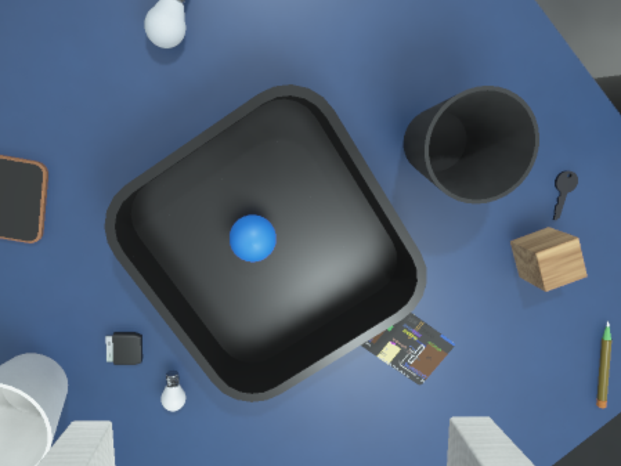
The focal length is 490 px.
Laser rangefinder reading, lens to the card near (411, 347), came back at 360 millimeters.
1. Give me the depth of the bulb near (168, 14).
The depth is 269 millimeters.
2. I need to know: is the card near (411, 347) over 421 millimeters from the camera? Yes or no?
no
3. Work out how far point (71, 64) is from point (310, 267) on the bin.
200 millimeters
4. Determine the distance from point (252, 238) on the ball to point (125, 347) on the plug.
Straight line: 123 millimeters.
